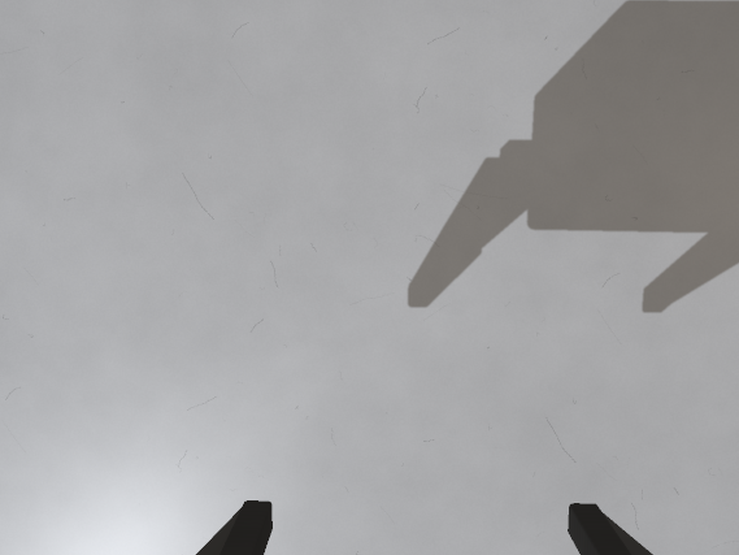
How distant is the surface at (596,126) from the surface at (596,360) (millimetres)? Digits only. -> 96
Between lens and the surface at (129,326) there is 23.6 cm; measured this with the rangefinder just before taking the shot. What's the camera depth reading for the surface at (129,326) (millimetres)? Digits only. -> 236
